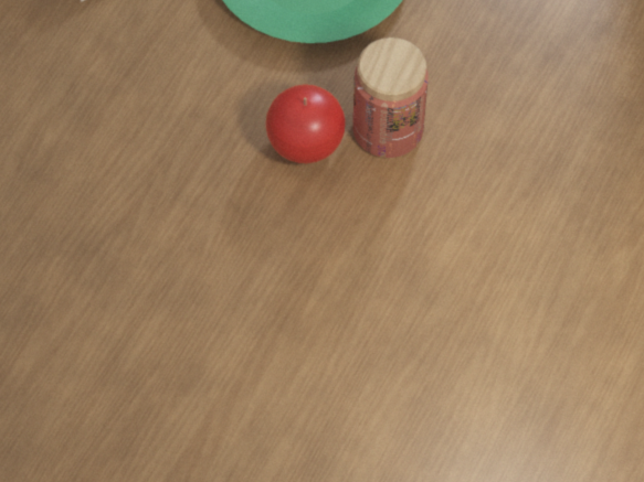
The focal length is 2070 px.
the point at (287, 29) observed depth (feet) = 6.7
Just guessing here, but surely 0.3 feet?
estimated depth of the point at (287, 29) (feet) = 6.7
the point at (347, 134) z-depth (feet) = 6.6
